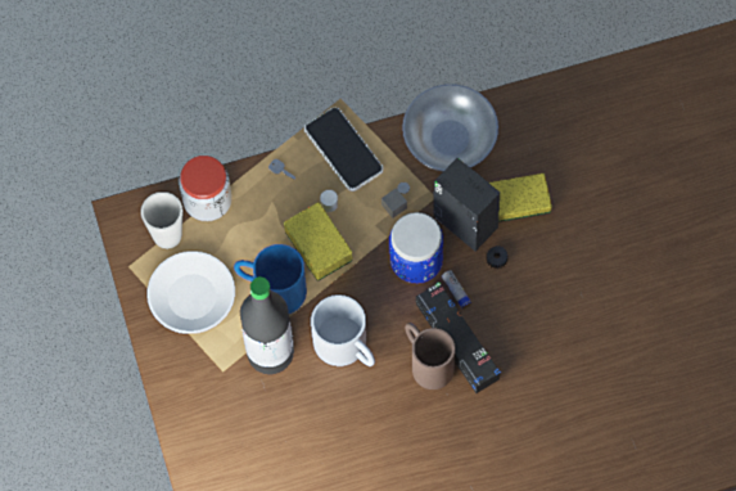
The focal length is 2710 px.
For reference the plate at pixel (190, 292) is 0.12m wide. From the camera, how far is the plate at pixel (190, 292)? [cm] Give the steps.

Physical size ≈ 12.0 cm, as given
Endpoints: (148, 292), (234, 292)
Apparent size = 234 - 148 = 86 px
Depth = focal length × physical size / apparent size = 2710 × 12.0 / 86 = 378.1 cm
